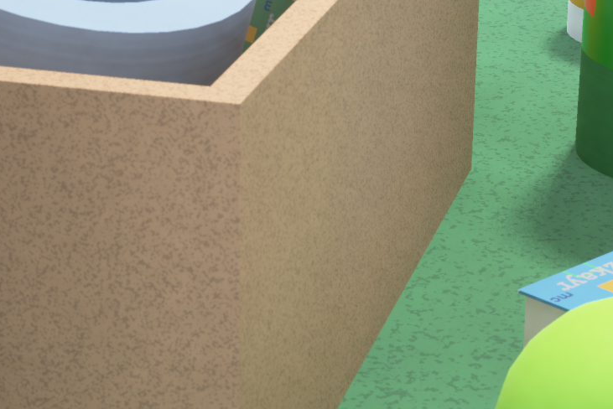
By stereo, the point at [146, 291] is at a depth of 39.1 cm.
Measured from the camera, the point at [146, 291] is 39.1 cm away.
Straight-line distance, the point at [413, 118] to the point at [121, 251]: 15.8 cm.
